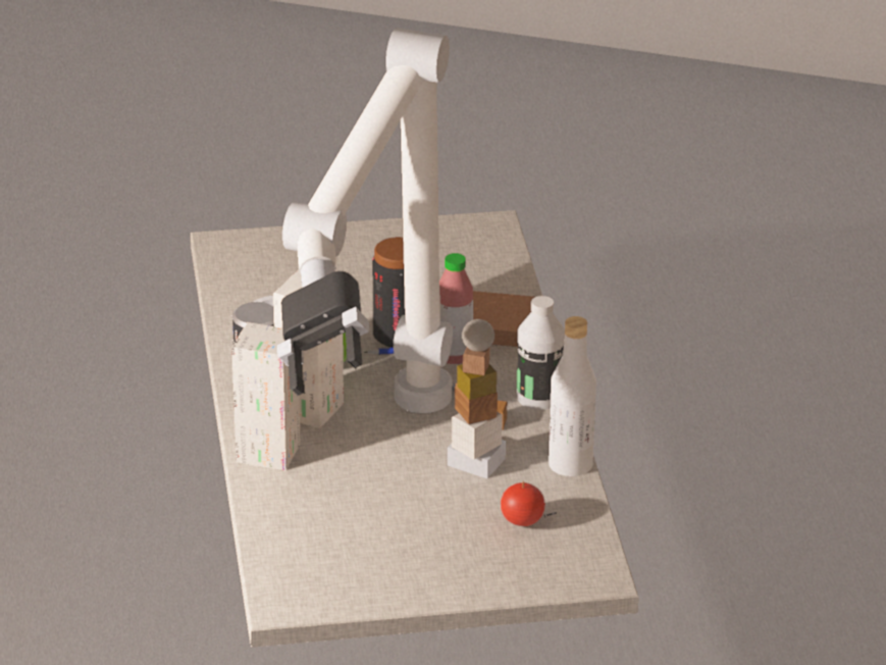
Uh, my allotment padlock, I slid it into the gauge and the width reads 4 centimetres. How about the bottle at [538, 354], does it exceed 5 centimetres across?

yes

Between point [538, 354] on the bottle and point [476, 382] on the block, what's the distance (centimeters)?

approx. 19 centimetres

